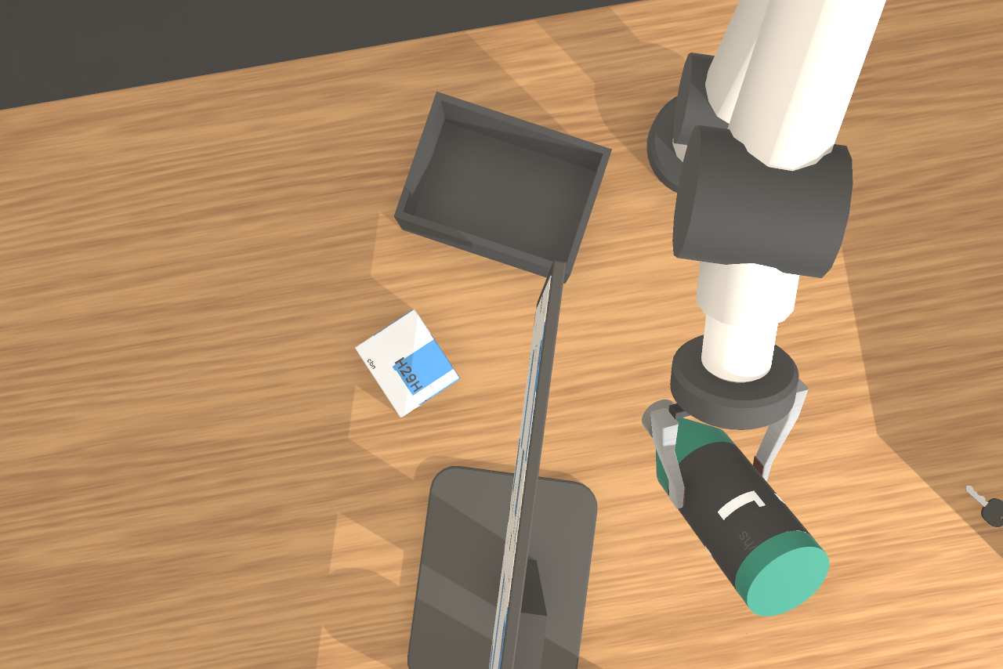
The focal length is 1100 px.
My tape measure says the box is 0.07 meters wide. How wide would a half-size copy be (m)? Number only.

0.035

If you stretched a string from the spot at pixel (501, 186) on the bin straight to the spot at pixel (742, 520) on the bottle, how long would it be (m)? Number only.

0.51

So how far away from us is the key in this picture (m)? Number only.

1.105

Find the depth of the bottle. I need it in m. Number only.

0.724

